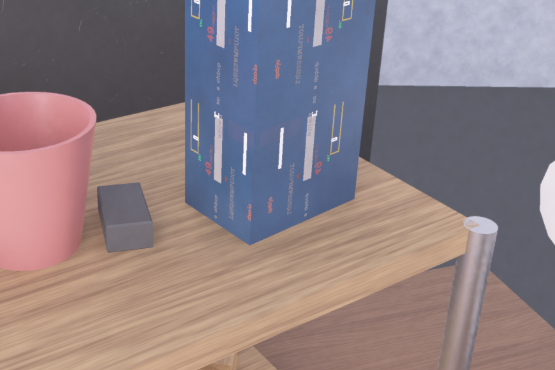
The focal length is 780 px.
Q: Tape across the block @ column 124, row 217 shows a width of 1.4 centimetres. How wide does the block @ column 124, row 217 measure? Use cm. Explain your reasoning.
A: Physical size ≈ 1.4 cm (given)
There's nothing to calculate: the width is 1.4 cm.
